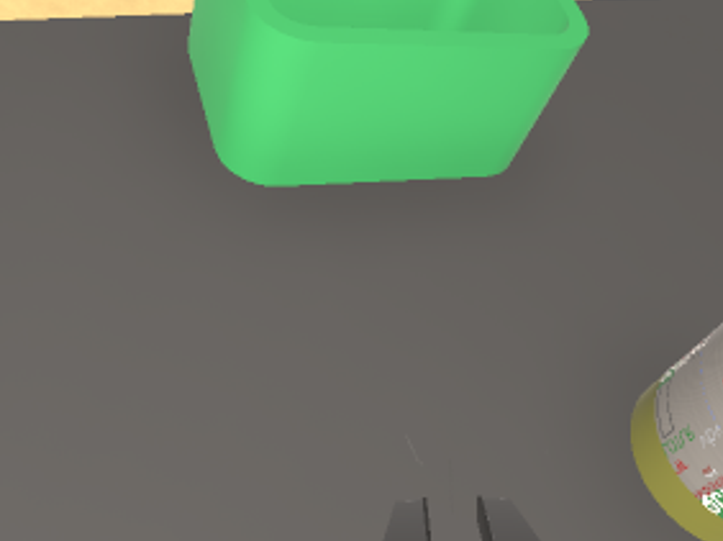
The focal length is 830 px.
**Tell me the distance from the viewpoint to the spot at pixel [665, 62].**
I'd say 40.8 cm.

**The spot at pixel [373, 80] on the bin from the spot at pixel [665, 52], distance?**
Estimated: 21.9 cm.

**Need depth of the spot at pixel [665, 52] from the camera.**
Roughly 41.3 cm from the viewpoint.

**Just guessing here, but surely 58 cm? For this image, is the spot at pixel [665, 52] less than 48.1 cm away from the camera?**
Yes.

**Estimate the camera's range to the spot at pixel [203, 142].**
Depth: 29.3 cm.

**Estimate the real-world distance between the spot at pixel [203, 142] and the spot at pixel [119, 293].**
Approximately 7 cm.

